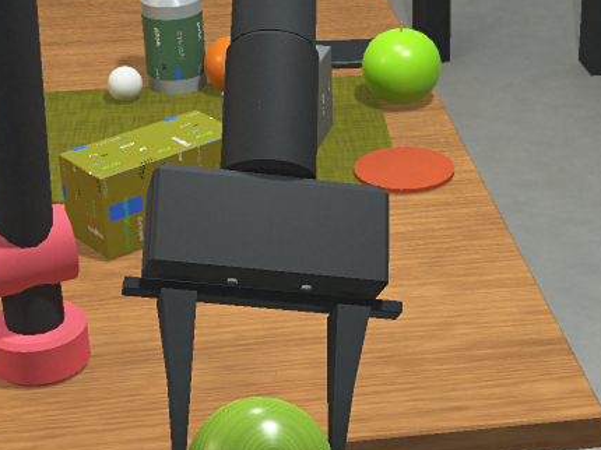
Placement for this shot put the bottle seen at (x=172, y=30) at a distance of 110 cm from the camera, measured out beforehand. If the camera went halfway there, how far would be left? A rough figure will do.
55 cm

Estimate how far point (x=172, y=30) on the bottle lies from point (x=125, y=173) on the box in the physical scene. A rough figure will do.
26 cm

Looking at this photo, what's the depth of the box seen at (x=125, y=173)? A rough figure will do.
87 cm

